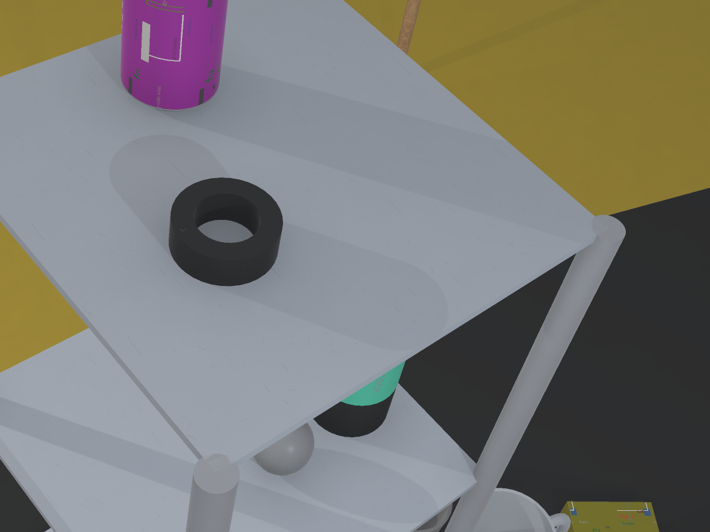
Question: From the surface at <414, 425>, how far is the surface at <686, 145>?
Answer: 77 inches

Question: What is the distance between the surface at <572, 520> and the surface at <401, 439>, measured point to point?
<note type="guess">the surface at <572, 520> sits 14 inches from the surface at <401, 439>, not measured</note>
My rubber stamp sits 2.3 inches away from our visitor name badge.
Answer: 13 inches

